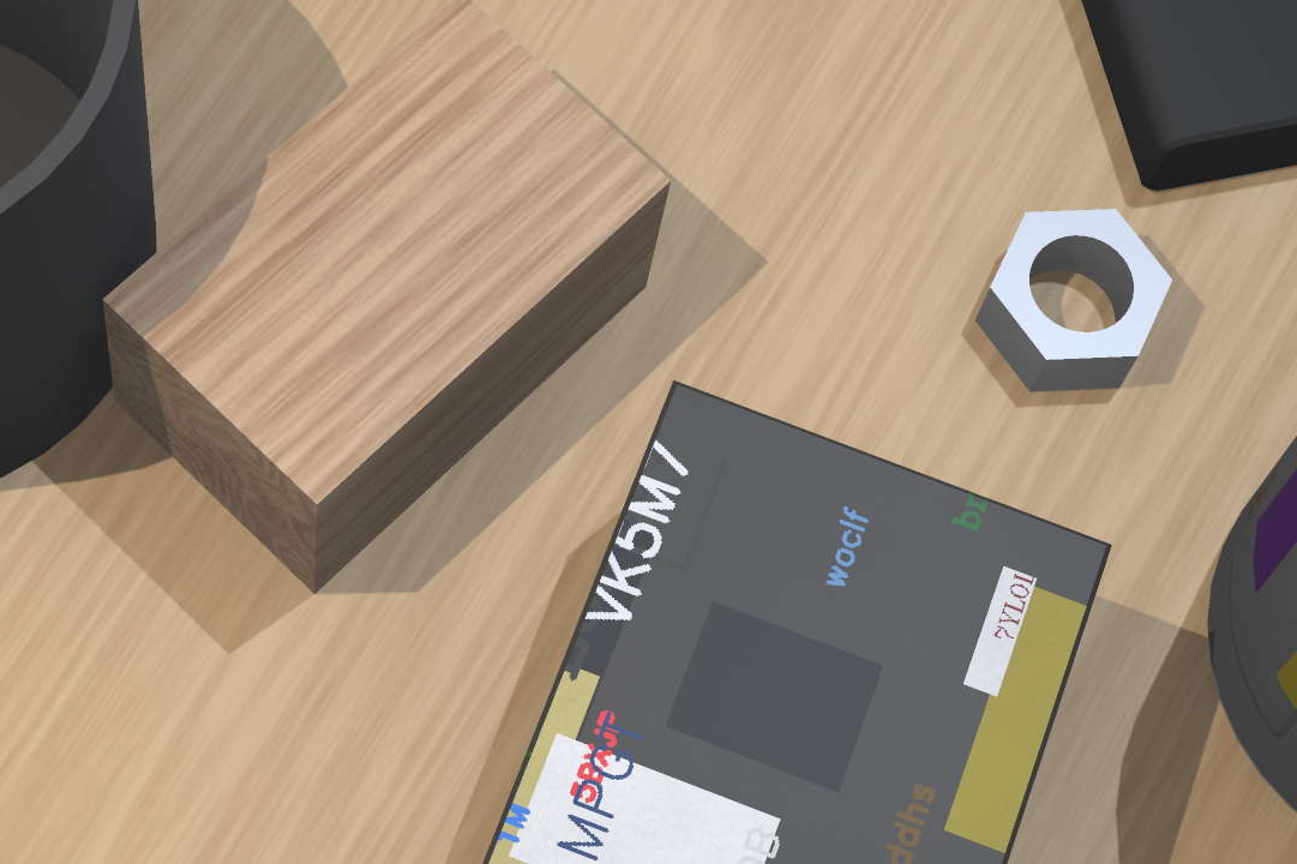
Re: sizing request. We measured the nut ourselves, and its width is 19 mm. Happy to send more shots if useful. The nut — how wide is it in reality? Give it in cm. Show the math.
Physical span ≈ 1.9 cm, as given
Answer: 1.9 cm
